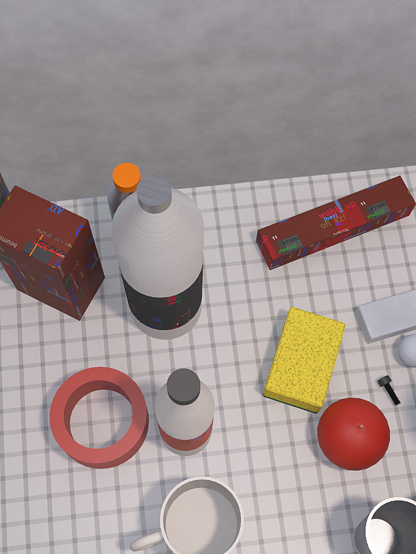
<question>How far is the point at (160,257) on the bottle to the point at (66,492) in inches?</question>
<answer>12.9 inches</answer>
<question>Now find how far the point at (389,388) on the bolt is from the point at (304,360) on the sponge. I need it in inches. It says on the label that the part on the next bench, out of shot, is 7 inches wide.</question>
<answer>4.3 inches</answer>
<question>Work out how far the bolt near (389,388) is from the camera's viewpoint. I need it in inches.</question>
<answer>37 inches</answer>
